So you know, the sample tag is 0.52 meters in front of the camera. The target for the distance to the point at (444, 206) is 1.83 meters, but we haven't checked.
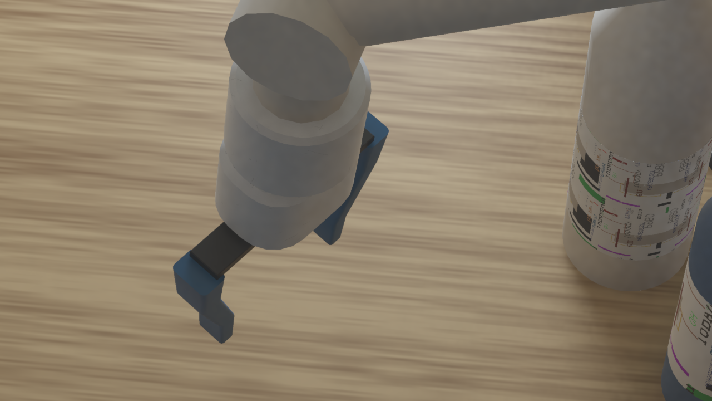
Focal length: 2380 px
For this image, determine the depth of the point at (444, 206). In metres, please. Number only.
1.65
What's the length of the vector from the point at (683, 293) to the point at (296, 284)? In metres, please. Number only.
0.28
